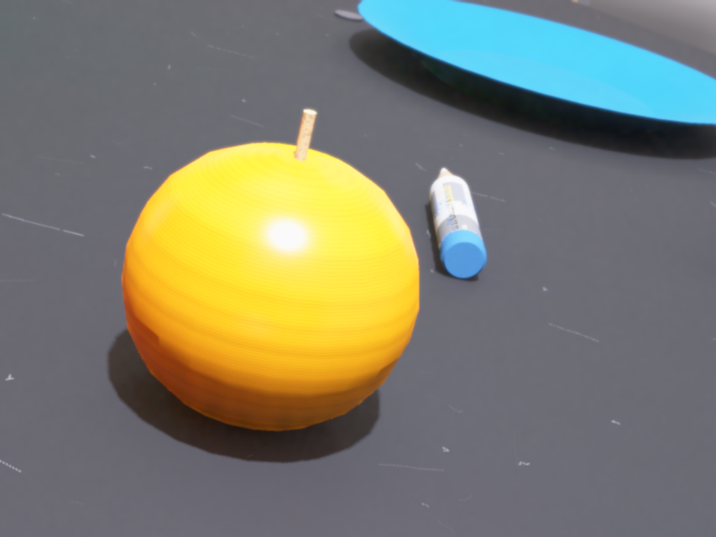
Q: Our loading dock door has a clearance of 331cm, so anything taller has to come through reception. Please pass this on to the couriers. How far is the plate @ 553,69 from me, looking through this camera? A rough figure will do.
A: 66cm
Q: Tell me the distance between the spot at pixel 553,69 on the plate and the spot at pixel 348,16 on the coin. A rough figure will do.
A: 13cm
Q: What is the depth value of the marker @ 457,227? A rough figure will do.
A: 34cm
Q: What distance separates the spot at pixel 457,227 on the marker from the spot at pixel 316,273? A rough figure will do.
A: 14cm
